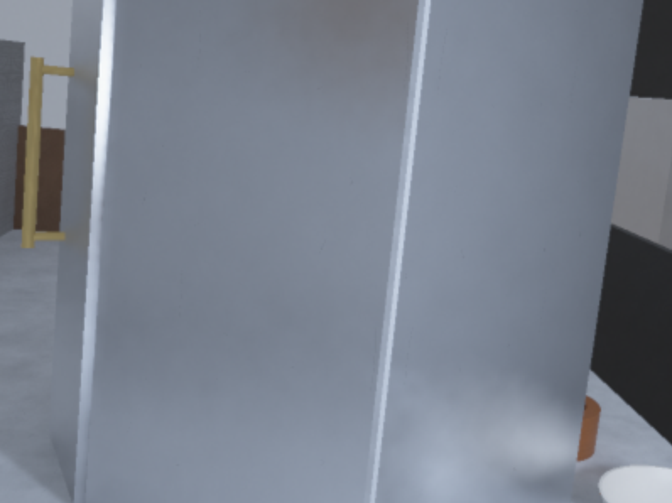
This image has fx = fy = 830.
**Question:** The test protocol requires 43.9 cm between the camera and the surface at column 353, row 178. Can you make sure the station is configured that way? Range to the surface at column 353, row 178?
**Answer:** The depth is 50.1 cm.

